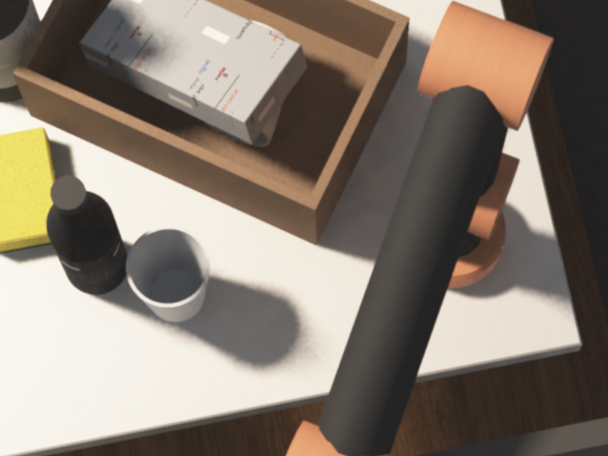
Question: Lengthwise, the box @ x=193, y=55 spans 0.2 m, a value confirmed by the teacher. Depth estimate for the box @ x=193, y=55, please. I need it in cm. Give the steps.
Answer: Physical size = 20.0 cm (from the question)
Edges: (104, 10), (284, 98)
Apparent size = sqrt((284 - 104)^2 + (98 - 10)^2) = 200 px
Focal length: about 2290 px
Distance from the camera = focal length * physical size / apparent size = 2290 * 20.0 / 200 = 229.0 cm
